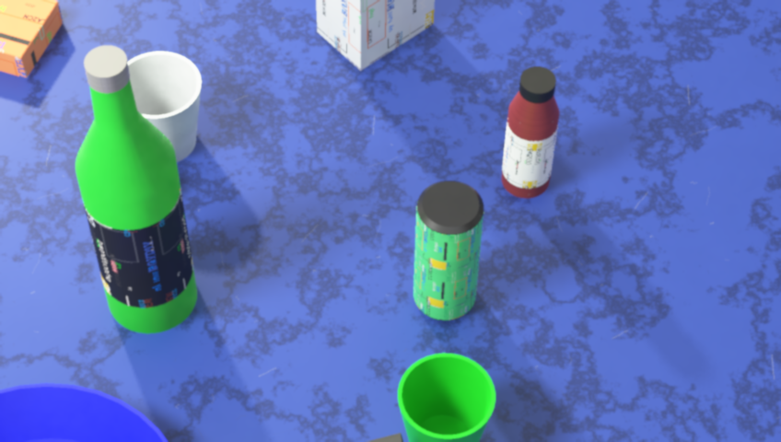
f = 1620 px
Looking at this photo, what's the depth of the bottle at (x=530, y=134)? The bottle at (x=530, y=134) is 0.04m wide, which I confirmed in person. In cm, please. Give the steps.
Physical size = 4.0 cm (given)
Opposite edges: (507, 129), (555, 135)
Apparent size = sqrt((555 - 507)^2 + (135 - 129)^2) = 48 px
Depth = focal length * physical size / apparent size = 1620 * 4.0 / 48 = 135.0 cm
